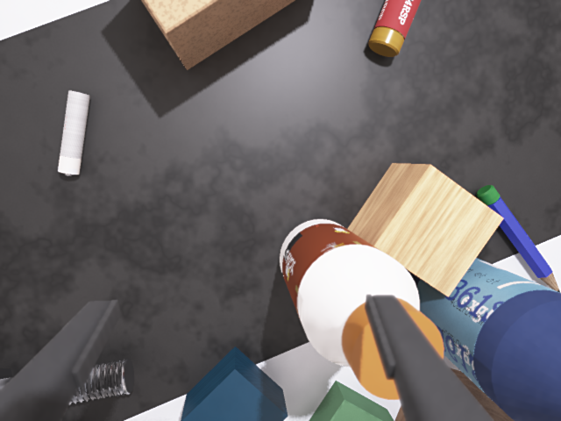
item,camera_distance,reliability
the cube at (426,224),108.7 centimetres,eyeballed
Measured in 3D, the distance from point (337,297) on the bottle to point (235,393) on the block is 11.5 centimetres.
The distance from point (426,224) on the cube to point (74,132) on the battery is 19 centimetres.
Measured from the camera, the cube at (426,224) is 20 centimetres away.
